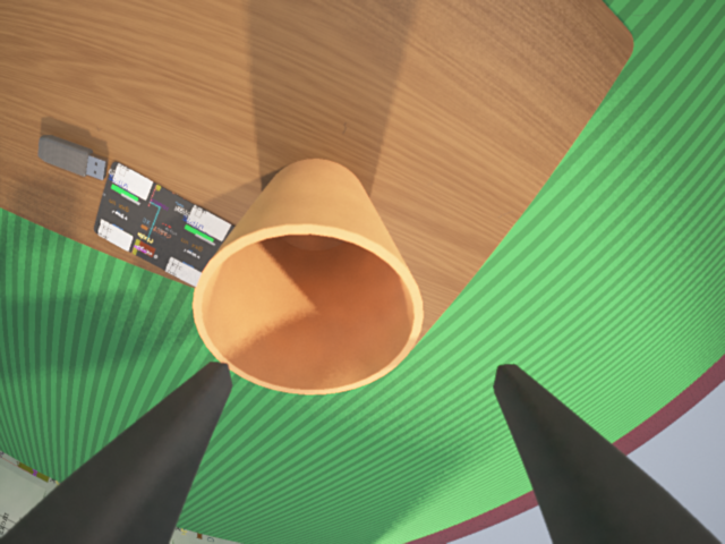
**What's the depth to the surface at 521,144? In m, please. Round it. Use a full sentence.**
The surface at 521,144 sits 0.18 meters from the camera.

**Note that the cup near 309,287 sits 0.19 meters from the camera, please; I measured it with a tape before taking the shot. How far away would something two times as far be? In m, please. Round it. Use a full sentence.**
That comes to 0.38 meters.

